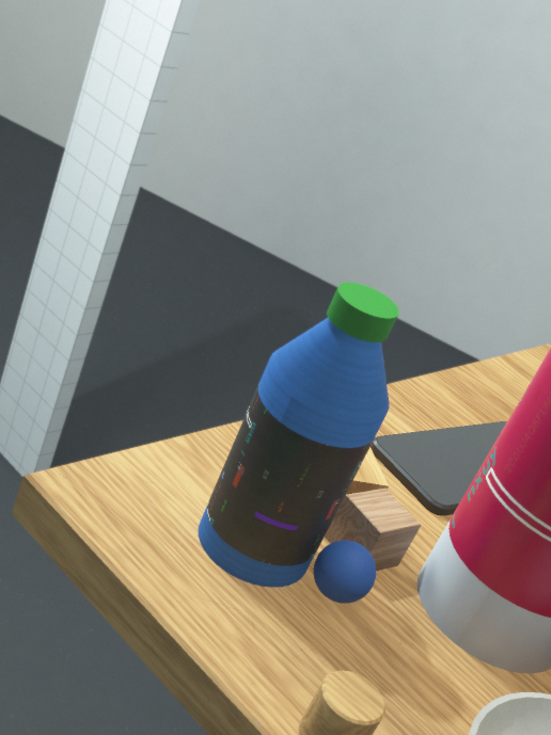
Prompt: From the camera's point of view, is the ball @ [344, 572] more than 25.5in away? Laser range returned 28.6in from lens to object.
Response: yep

